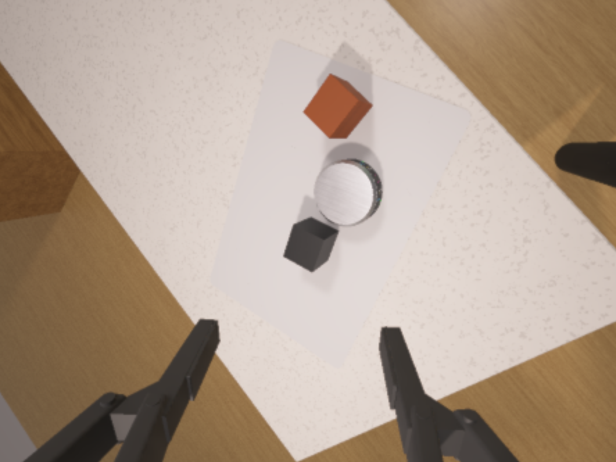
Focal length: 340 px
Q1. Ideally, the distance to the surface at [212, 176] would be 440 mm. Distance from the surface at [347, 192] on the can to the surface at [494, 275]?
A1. Roughly 202 mm in a straight line.

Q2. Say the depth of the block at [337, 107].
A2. Depth: 375 mm.

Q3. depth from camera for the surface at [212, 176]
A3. That's 554 mm.

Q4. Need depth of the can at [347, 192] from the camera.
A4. Close to 417 mm.

